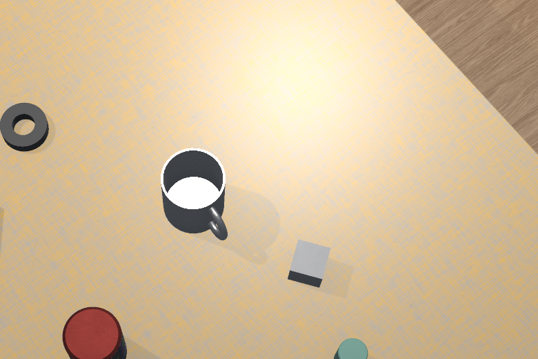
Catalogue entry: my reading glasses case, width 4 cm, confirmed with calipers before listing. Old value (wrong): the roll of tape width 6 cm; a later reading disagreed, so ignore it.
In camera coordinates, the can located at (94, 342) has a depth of 145 cm.
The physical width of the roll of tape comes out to 7 cm.
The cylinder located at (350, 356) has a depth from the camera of 150 cm.
